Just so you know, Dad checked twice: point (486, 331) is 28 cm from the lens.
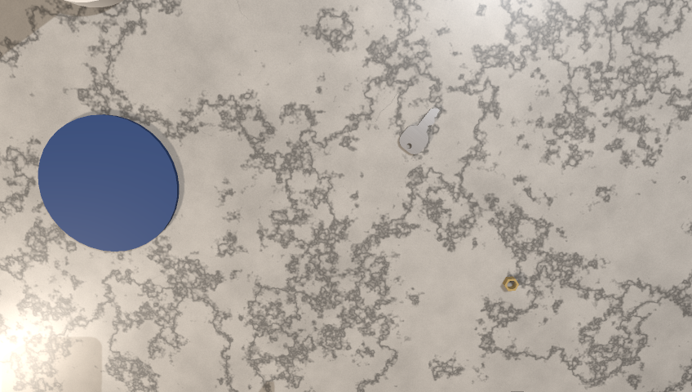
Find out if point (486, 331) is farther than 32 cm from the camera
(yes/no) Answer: no
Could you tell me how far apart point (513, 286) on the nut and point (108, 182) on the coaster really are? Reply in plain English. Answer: 24 cm
